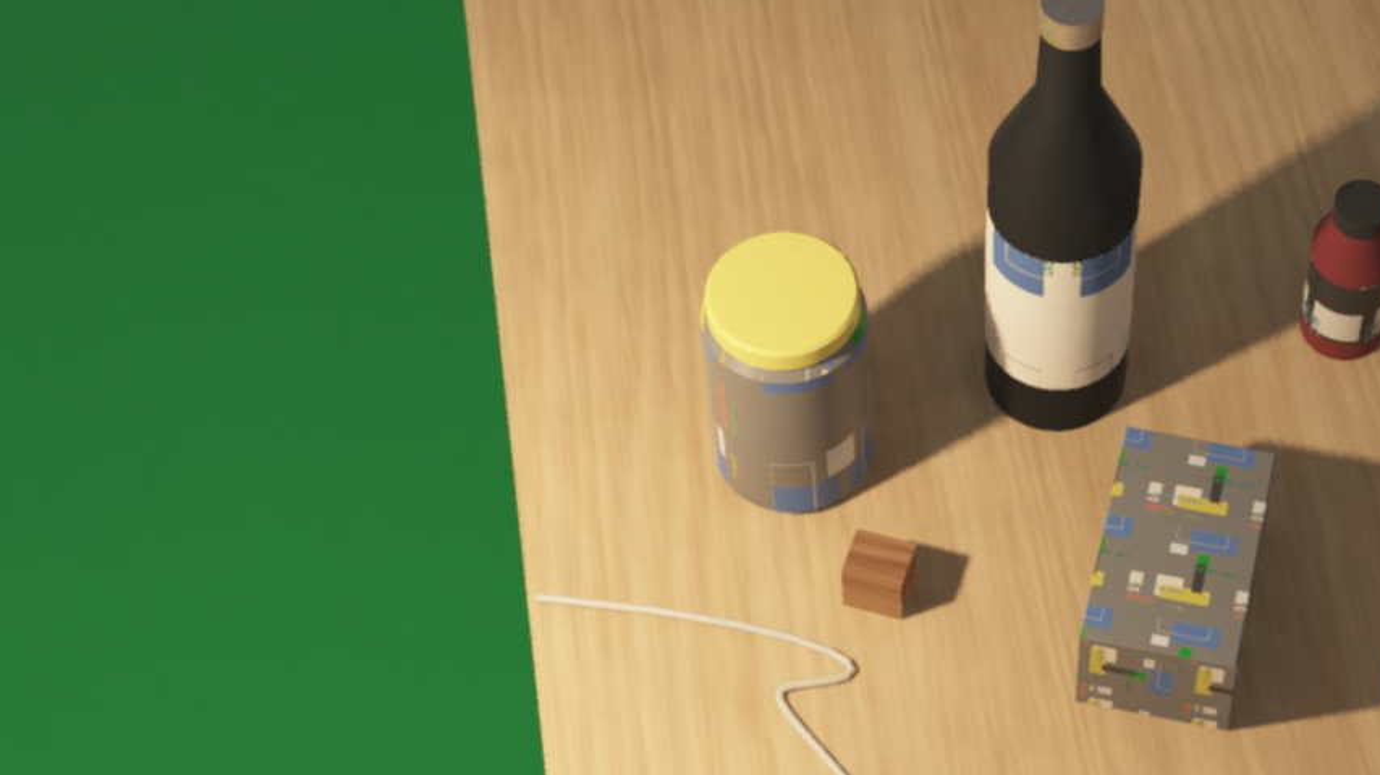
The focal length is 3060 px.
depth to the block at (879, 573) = 1.53m.
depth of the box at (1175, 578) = 1.49m.
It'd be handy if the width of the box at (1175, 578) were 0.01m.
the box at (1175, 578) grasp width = 0.08m.
